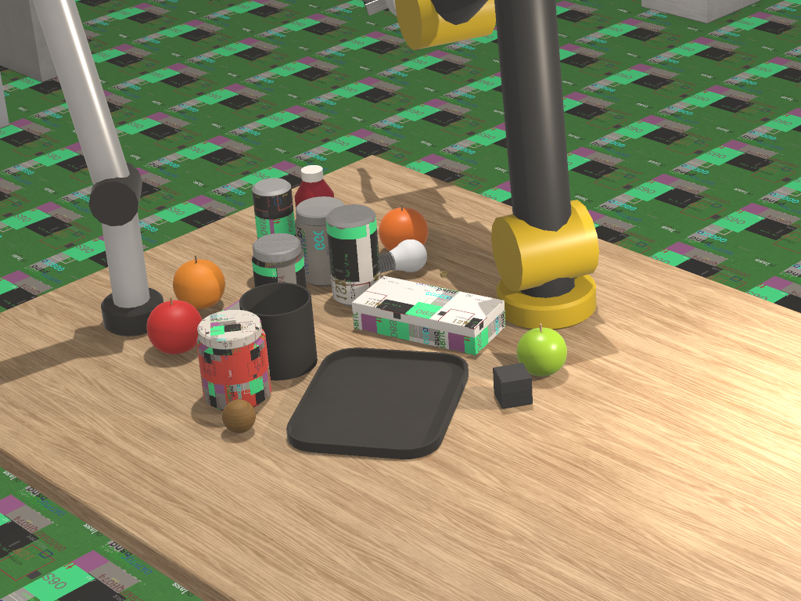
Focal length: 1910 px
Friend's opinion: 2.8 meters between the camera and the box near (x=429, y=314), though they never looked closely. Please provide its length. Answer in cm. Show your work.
Distance: about 244.6 cm
Edge pixels: (354, 300), (500, 330)
Apparent size = sqrt((500 - 354)^2 + (330 - 300)^2) = 149 px
Physical size = distance * apparent size / focal length = 244.6 * 149 / 1910 = 19.1 cm
